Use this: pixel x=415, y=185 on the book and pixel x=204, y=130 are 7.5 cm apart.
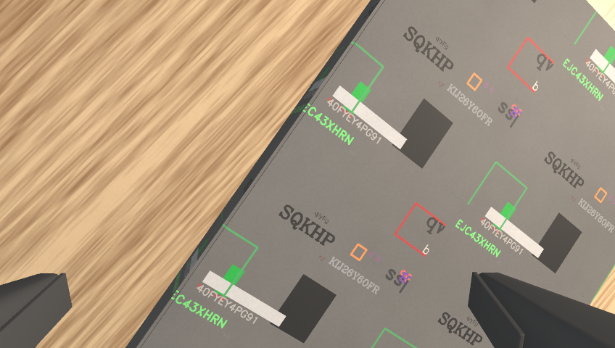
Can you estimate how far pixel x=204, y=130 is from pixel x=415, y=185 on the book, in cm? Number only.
7.5
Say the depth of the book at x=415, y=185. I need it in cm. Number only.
13.5
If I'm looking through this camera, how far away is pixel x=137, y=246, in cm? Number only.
13.9
